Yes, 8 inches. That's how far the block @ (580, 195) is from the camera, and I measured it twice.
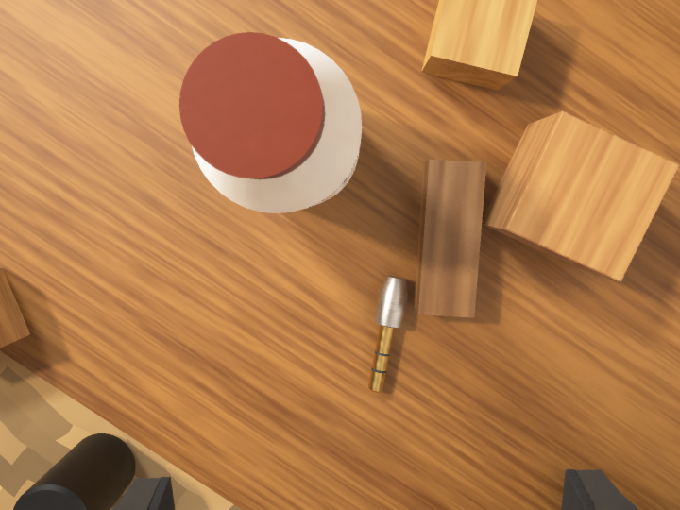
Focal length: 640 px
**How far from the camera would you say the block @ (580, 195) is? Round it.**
8 inches

